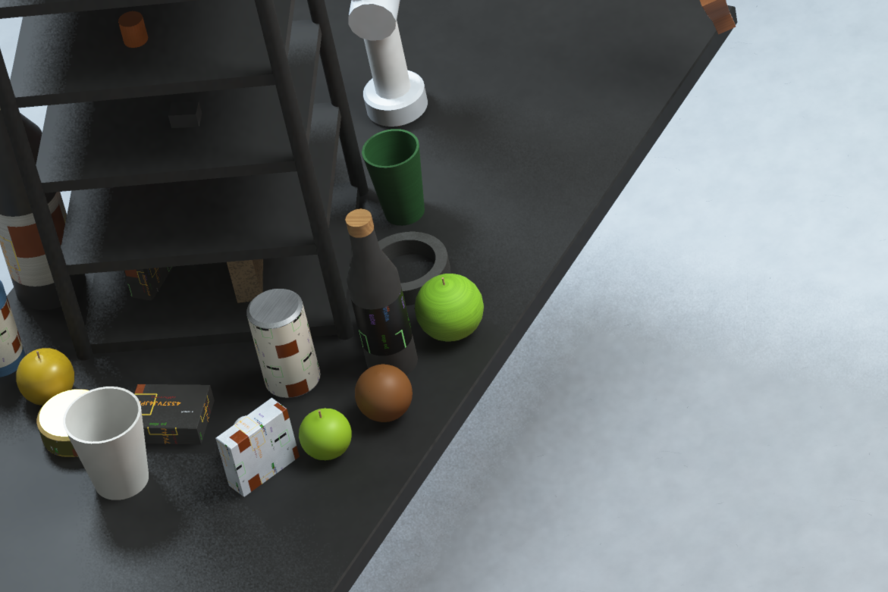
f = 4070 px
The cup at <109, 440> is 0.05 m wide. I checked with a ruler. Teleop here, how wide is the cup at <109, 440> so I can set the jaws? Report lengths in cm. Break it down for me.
Real size = 5.0 cm (your figure)
No estimate is needed, so the answer is 5.0 cm.
